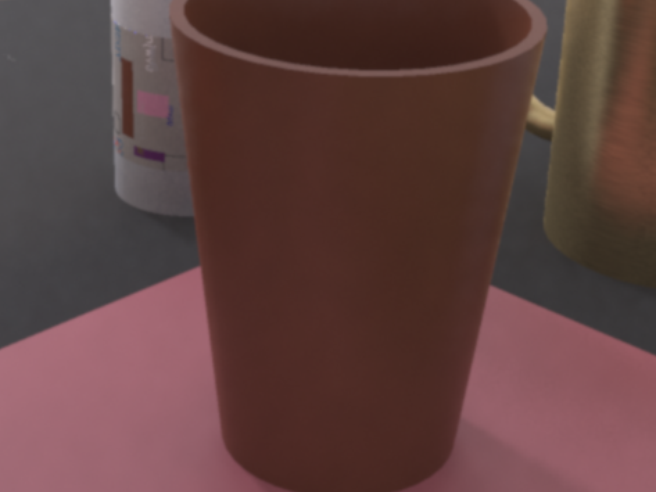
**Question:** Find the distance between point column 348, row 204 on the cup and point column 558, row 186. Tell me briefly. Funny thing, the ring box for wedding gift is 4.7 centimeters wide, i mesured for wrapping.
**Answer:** About 18.3 centimeters.

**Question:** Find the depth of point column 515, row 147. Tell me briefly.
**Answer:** About 32 centimeters.

